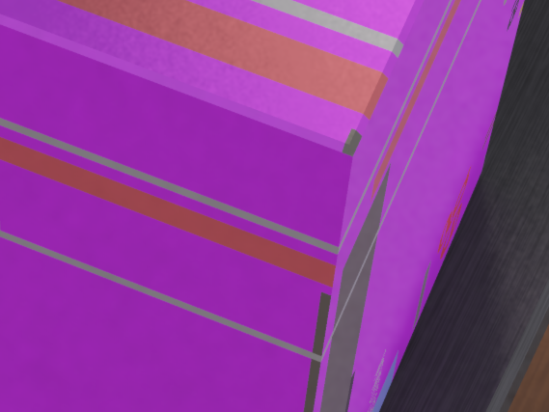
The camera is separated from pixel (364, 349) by 37cm.
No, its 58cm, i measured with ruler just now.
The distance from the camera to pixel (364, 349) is 58cm.
